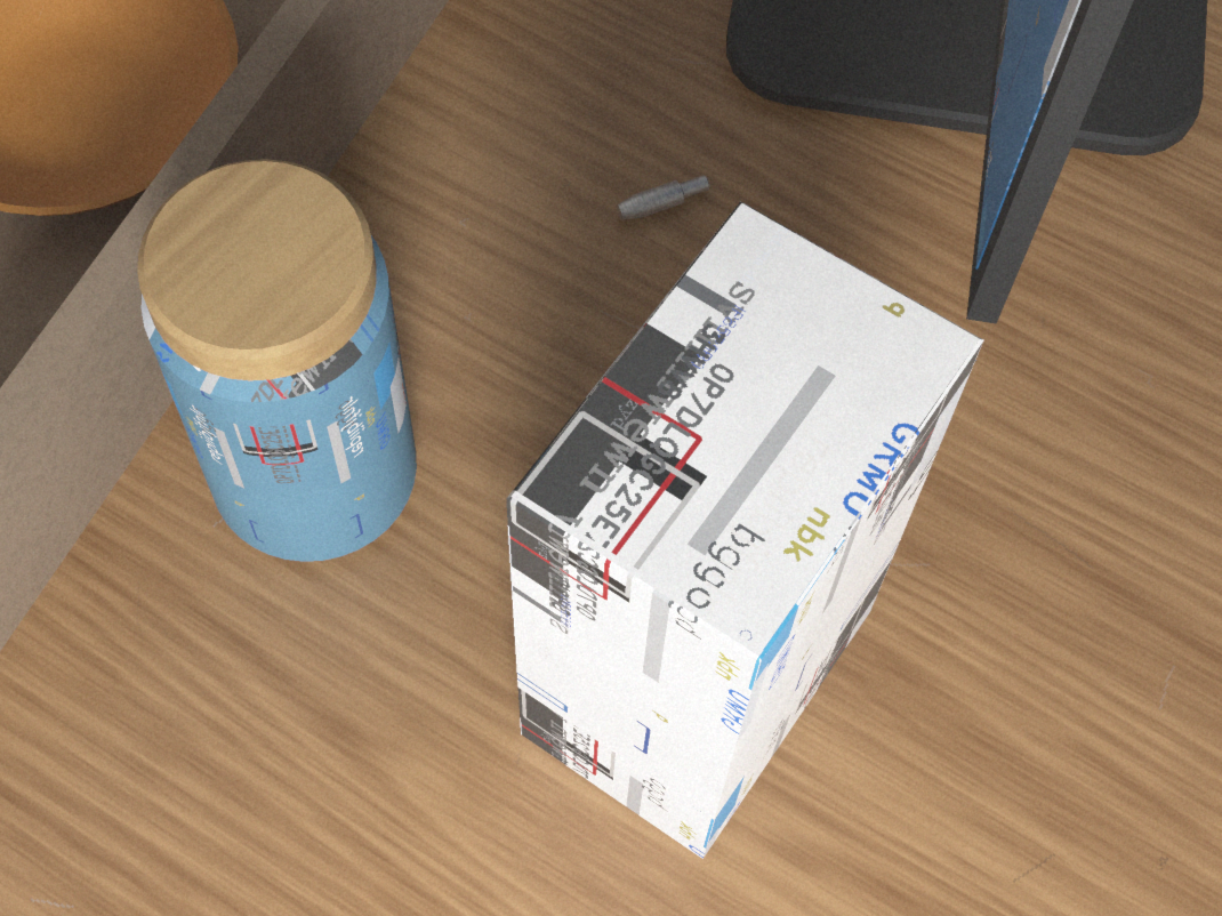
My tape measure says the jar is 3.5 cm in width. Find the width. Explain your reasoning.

Real span ≈ 3.5 cm (given)
So the width is 3.5 cm.
